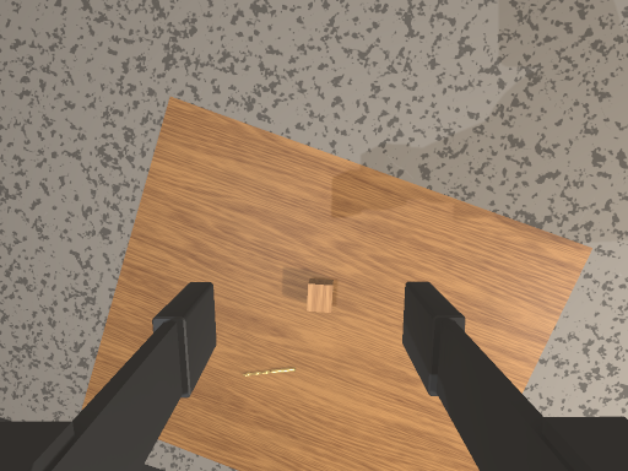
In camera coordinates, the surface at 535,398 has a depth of 369mm.
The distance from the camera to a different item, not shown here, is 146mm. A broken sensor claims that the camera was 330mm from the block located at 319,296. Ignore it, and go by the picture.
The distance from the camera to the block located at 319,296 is 350mm.
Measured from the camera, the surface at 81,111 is 367mm away.
